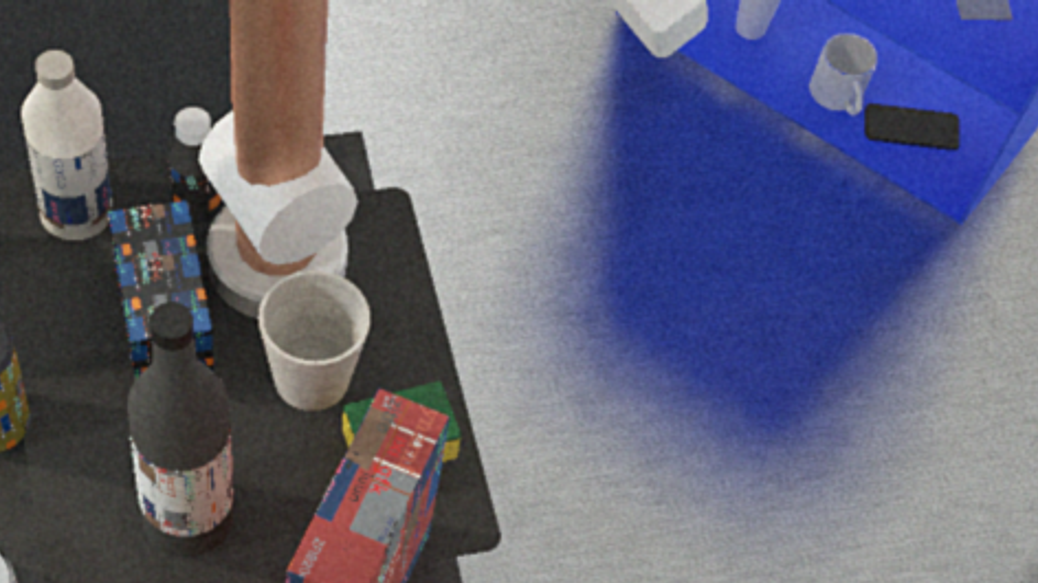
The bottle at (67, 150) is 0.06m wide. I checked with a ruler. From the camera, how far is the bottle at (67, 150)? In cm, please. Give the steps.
Physical span = 6.0 cm (from the question)
Edge pixels: (29, 150), (103, 139)
Span in pixels = sqrt((103 - 29)**2 + (150 - 139)**2) = 75 px
Focal length ~ 1870 px
Depth = focal length * physical span / span in pixels = 1870 * 6.0 / 75 = 149.6 cm
